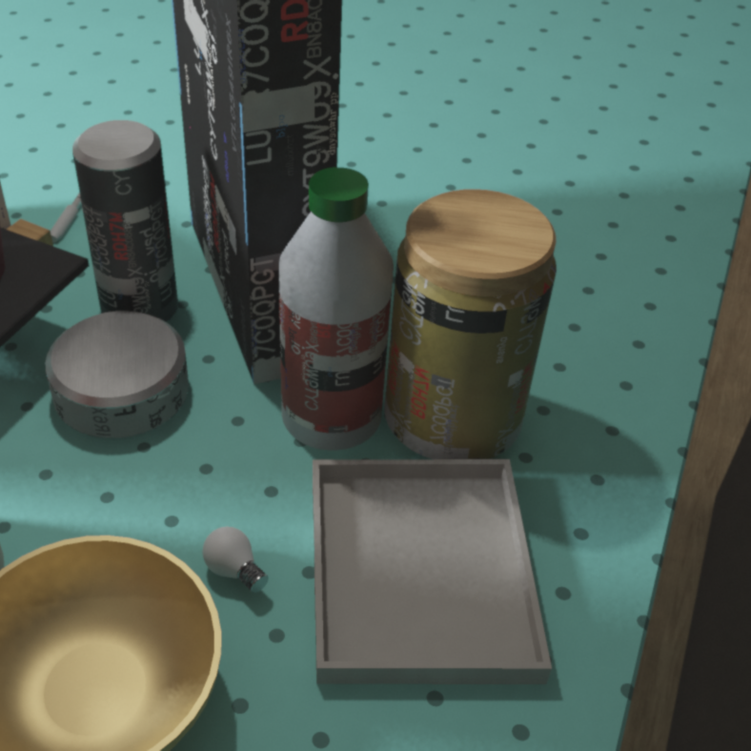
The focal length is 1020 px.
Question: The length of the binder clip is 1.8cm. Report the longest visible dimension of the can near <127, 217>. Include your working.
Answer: Depth ≈ 63.9 cm
Endpoints: (113, 120), (134, 310)
Apparent size = sqrt((134 - 113)^2 + (310 - 120)^2) = 191 px
Actual size = depth * apparent size / focal length = 63.9 * 191 / 1020 = 12.0 cm
